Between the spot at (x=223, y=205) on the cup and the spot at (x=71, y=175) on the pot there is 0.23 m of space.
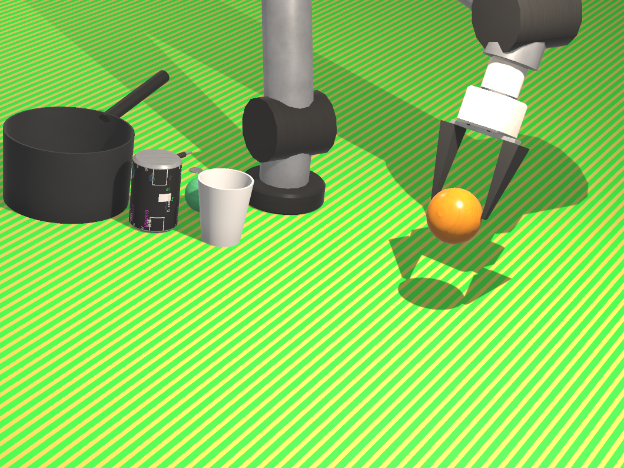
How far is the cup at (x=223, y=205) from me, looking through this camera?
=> 2.41 m
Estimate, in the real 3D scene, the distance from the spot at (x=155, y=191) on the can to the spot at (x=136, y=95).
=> 0.26 m
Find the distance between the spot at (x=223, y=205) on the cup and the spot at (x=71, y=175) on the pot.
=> 0.23 m
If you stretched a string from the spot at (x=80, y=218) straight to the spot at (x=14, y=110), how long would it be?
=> 0.48 m
